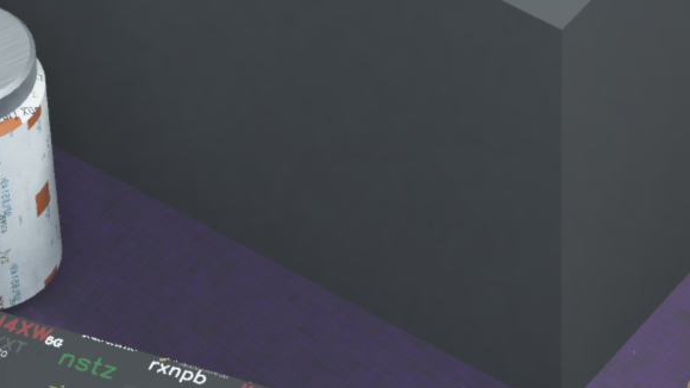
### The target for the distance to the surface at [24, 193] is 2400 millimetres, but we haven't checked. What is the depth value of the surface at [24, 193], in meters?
Approximately 2.11 m

